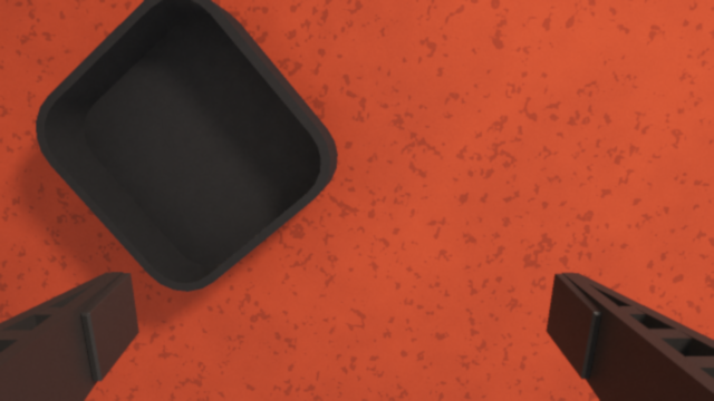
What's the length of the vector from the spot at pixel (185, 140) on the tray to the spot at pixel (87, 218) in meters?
Roughly 0.07m.

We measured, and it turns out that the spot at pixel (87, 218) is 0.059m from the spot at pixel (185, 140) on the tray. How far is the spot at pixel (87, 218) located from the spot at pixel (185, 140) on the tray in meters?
0.059m.

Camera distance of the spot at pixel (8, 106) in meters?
Roughly 0.196m.

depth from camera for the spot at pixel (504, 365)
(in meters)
Roughly 0.2m.

